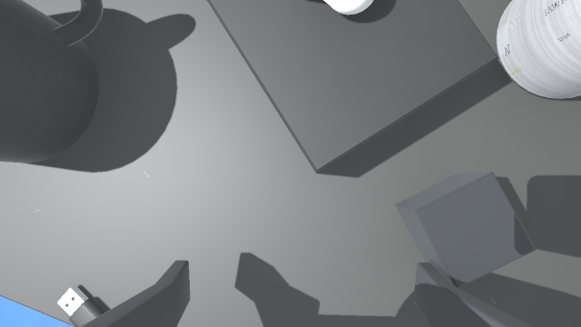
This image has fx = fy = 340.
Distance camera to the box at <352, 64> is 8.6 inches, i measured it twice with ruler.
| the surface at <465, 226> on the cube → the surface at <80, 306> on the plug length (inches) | 11.4 |
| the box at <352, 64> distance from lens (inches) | 8.6 |
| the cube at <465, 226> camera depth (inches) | 8.2 |
